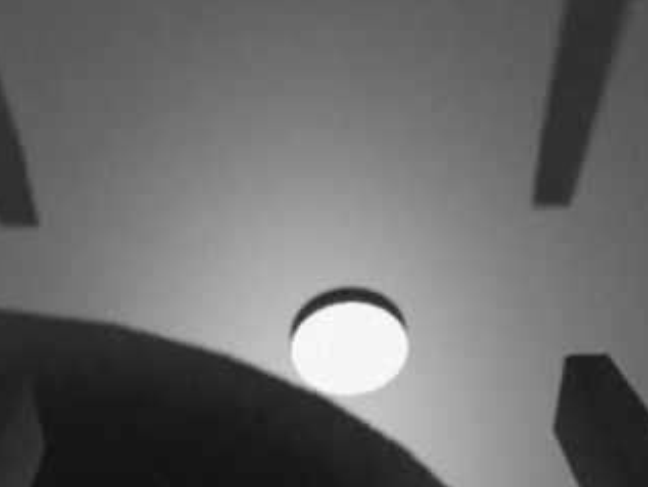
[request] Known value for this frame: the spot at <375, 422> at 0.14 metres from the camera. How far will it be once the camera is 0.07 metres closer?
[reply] 0.07 metres
